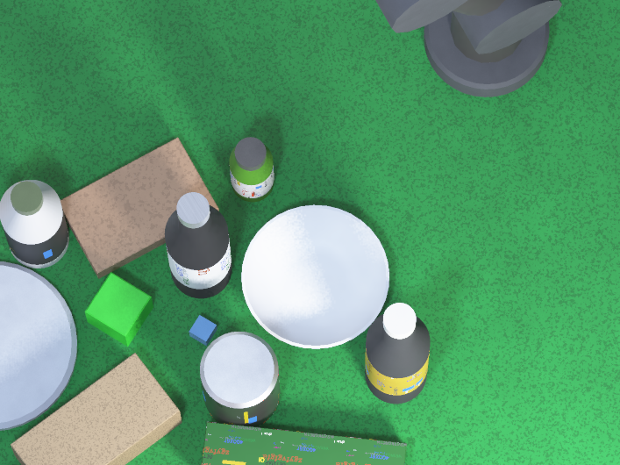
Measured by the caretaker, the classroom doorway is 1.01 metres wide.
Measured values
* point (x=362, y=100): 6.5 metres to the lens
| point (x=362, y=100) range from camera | 6.5 metres |
